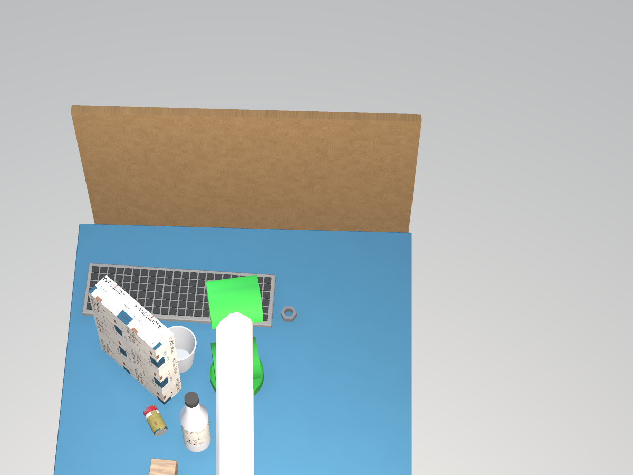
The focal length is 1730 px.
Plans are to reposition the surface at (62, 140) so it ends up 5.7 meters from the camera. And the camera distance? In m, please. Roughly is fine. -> 5
